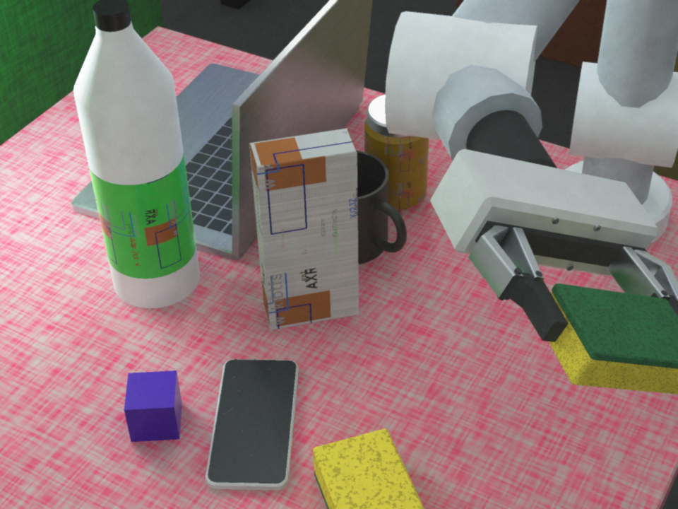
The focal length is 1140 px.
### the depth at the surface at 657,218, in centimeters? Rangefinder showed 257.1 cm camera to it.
Depth: 257.1 cm.

